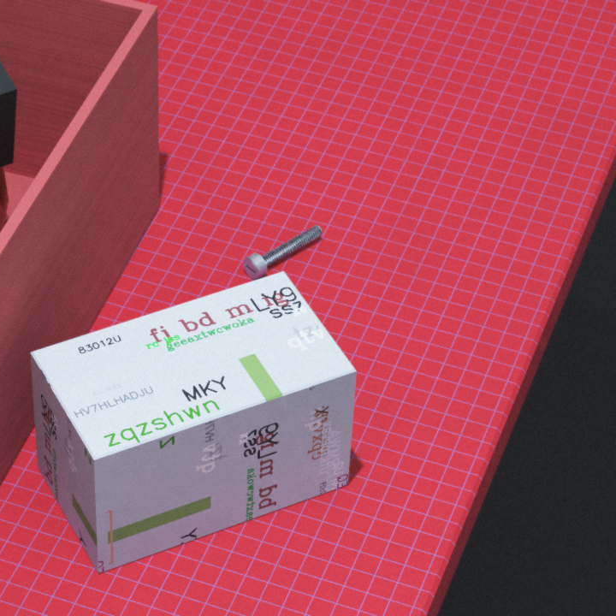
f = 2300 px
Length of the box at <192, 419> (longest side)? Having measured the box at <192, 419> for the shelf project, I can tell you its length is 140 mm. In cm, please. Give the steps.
True span ≈ 14.0 cm (as stated)
So the length is 14.0 cm.
